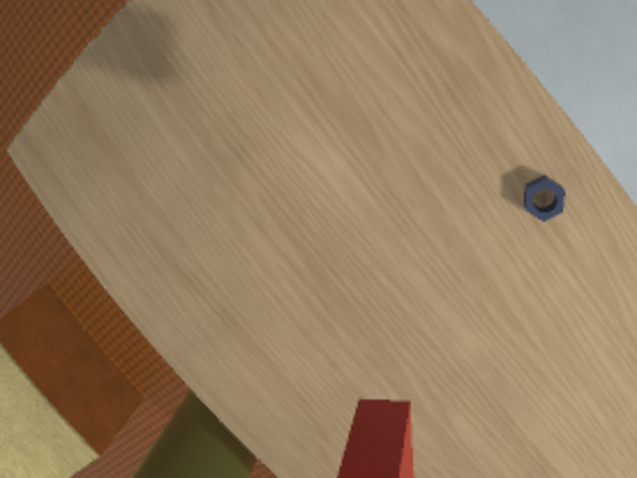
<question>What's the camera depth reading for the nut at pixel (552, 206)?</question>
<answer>about 22.3 cm</answer>
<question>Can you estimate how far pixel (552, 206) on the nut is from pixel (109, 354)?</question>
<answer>about 124.8 cm</answer>
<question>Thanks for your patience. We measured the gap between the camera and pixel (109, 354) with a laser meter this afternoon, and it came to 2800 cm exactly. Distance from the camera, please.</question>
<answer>Roughly 128.5 cm. The 2800 cm figure must have the wrong number or unit.</answer>
